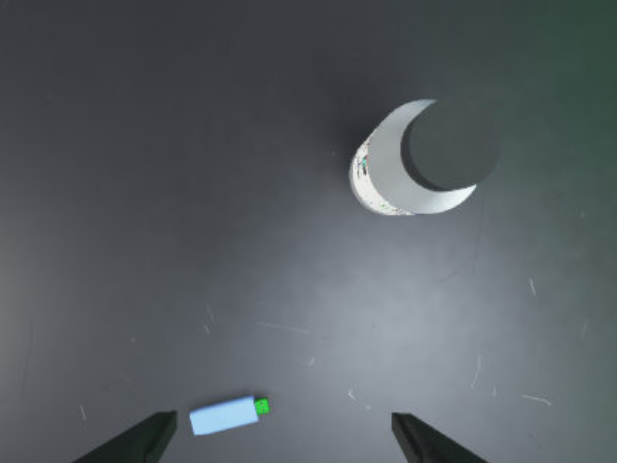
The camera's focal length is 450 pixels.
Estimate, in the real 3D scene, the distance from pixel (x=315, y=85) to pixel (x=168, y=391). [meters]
Roughly 0.186 metres

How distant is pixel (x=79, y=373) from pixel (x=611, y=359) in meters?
Roughly 0.294 metres

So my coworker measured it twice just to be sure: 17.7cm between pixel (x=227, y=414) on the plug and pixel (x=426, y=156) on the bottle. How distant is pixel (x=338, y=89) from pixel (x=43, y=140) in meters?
Roughly 0.163 metres

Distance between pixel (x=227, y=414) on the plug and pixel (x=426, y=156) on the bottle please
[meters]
0.177 metres

